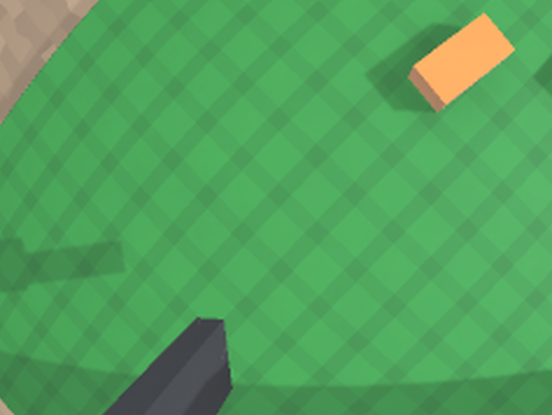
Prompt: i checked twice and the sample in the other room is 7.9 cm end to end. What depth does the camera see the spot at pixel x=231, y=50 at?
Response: Close to 38.4 cm.

